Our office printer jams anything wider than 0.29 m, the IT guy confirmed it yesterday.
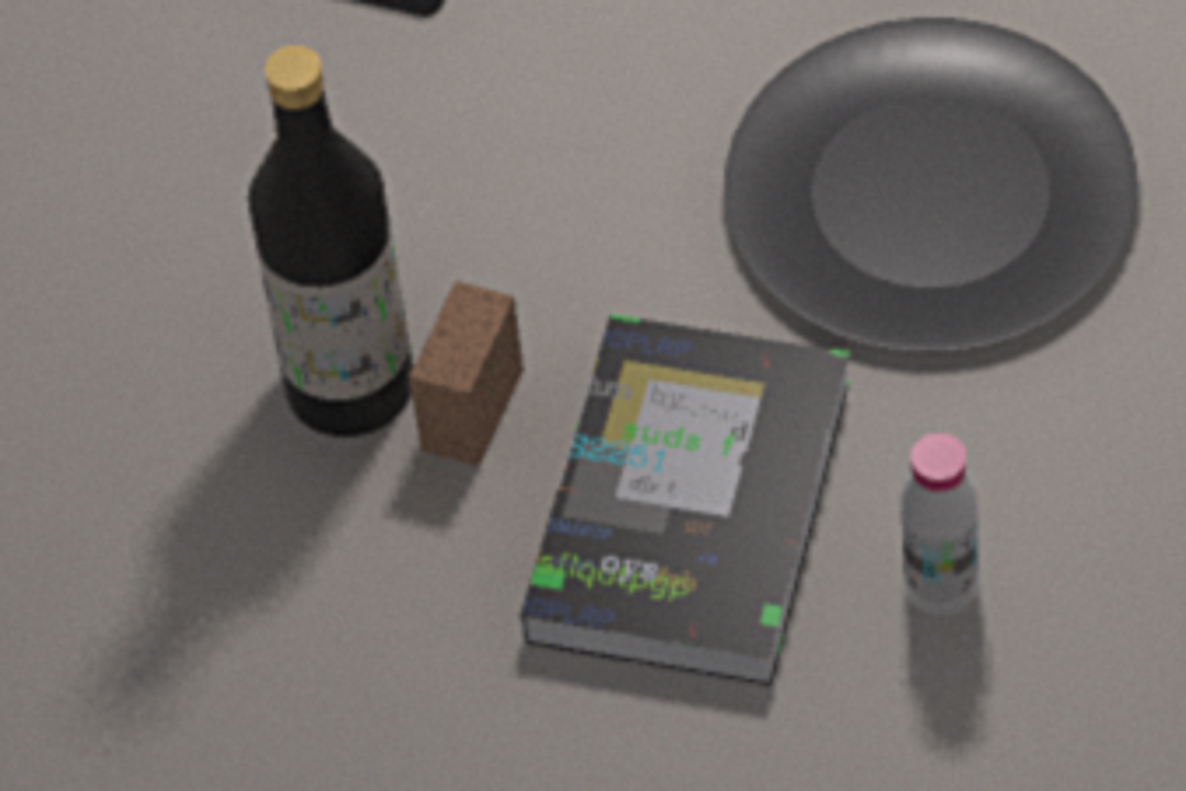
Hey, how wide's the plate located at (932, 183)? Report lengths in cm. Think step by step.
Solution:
Distance ≈ 297.3 cm
Edge pixels: (725, 183), (1135, 183)
Apparent size = 1135 − 725 = 410 px
Focal length ≈ 4980 px
True size = distance × apparent size ÷ focal length = 297.3 × 410 ÷ 4980 = 24.5 cm
